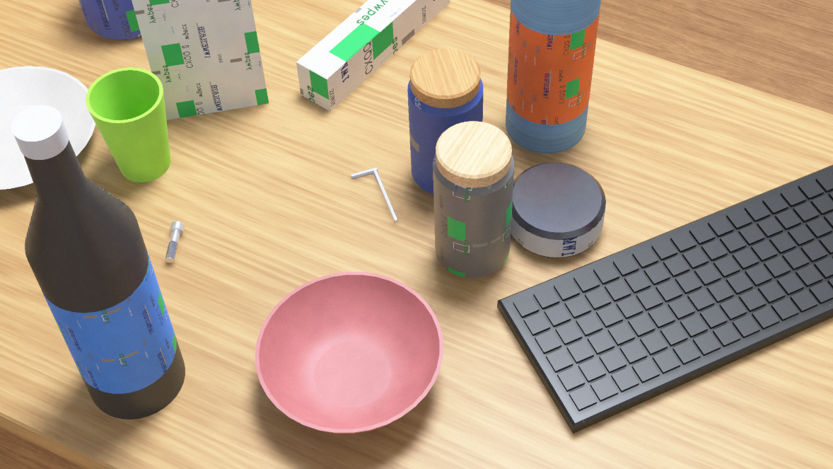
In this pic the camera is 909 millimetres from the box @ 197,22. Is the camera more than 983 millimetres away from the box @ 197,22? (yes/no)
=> No
